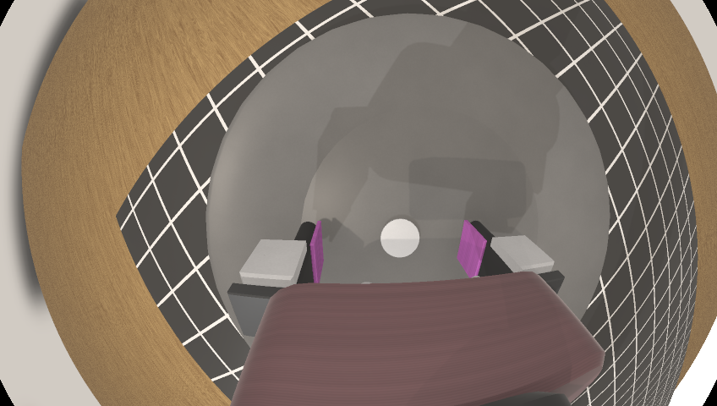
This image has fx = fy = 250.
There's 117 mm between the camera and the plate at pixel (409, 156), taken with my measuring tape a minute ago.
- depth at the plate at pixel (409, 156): 117 mm
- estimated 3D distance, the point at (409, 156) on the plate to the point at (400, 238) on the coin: 40 mm
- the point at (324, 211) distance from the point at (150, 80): 1236 mm
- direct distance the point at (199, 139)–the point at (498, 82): 176 mm
